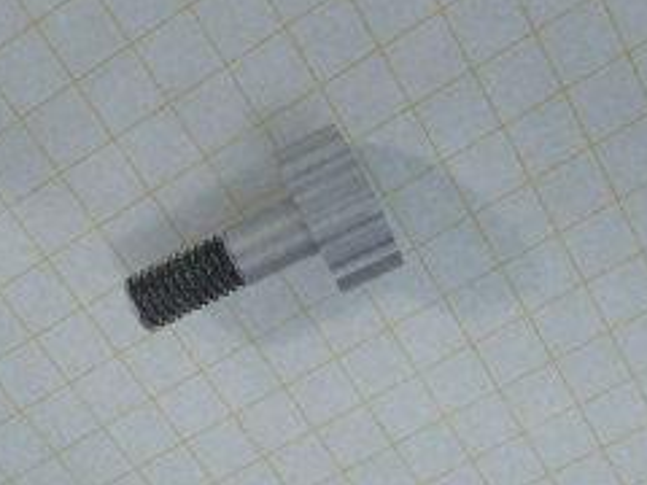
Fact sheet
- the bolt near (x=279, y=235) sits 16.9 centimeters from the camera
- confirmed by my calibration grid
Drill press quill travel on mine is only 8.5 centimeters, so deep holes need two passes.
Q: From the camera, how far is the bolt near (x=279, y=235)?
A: 16.9 centimeters
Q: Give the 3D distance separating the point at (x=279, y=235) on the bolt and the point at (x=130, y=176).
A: 4.2 centimeters
